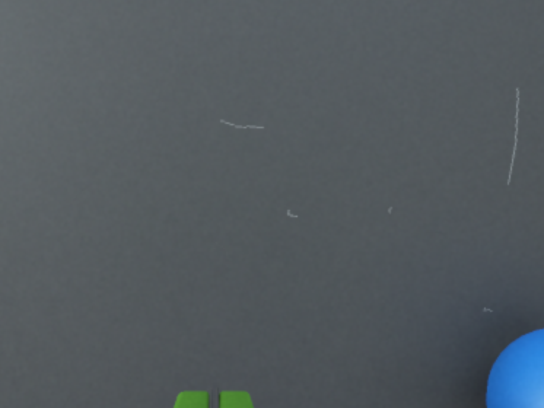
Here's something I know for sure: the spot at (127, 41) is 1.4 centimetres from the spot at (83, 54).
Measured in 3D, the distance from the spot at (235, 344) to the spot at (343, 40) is 10.3 centimetres.
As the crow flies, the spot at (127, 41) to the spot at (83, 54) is 1.4 centimetres.
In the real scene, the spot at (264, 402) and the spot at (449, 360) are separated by 6.3 centimetres, point to point.
